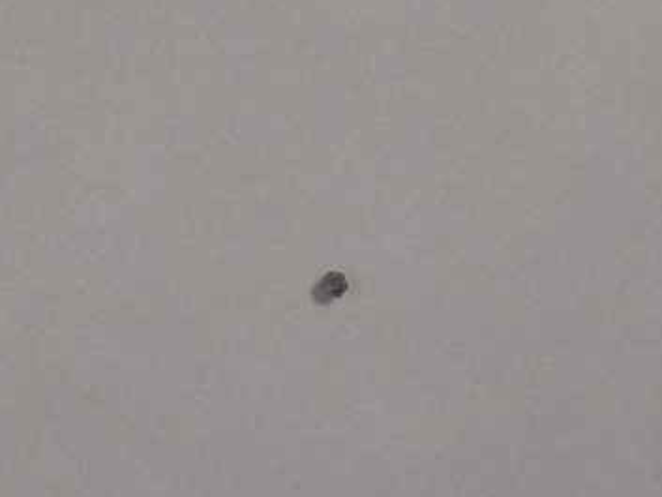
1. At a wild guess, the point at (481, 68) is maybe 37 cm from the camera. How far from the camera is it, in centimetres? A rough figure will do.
38
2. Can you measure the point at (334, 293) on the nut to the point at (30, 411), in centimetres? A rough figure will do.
13
